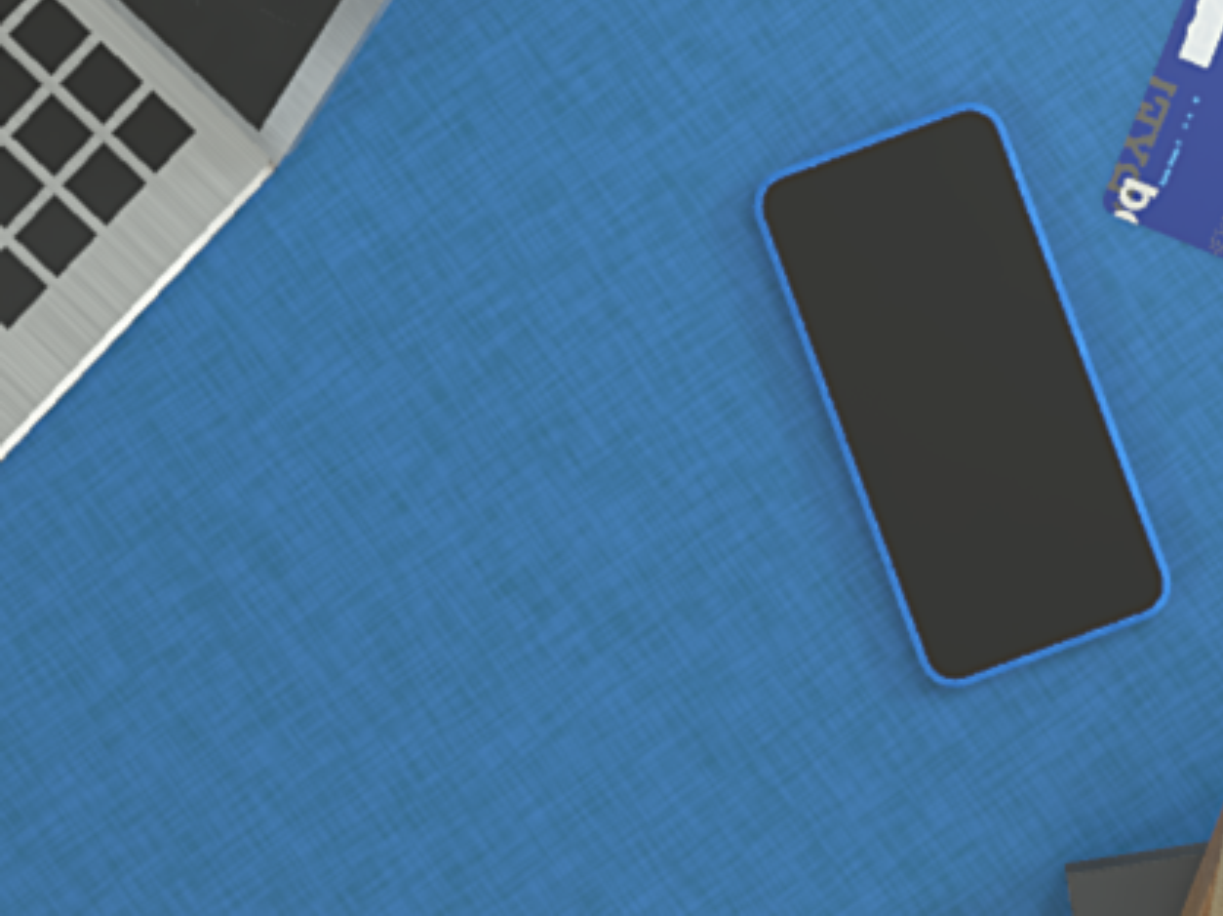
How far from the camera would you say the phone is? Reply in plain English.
The camera sees the phone at a depth of 1.72 meters.
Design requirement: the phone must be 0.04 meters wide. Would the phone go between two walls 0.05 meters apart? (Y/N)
N
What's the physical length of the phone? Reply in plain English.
The span of the phone along its longest direction is 0.15 meters.
